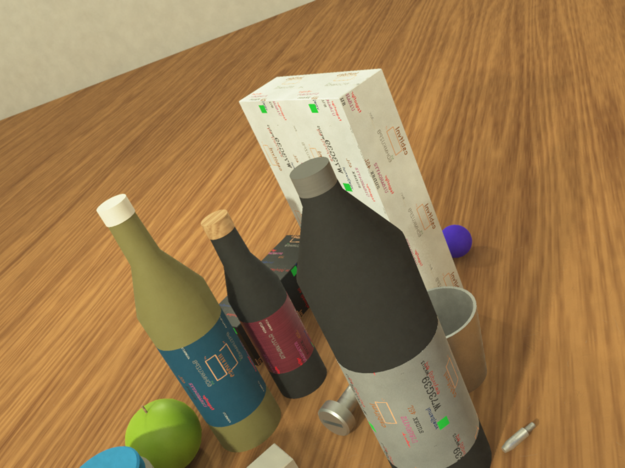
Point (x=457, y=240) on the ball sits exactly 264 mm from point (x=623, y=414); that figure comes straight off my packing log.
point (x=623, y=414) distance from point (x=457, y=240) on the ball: 264 mm
